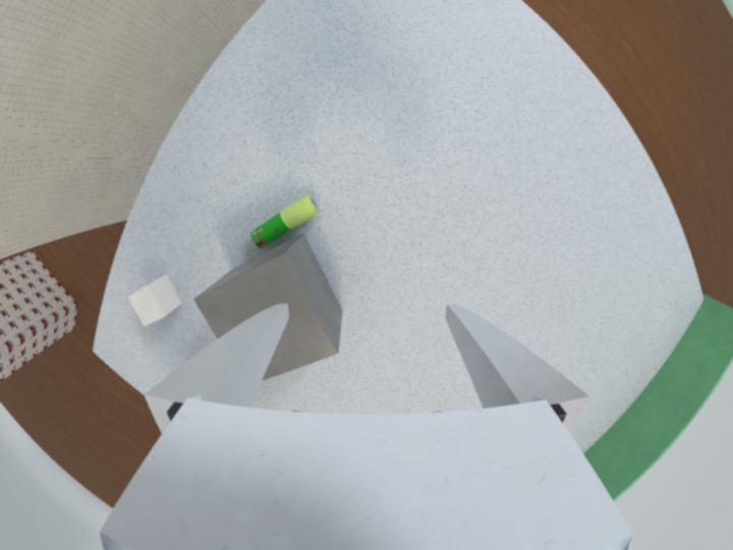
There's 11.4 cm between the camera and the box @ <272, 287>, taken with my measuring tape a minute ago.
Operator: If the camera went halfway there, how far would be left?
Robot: It works out to 5.7 cm.
